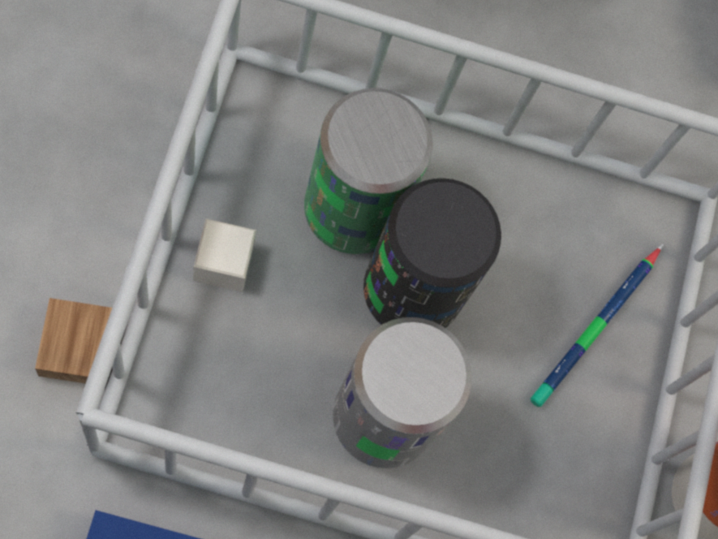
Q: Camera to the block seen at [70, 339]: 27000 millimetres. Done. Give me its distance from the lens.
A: Roughly 865 millimetres. The 27000 millimetres figure must have the wrong number or unit.
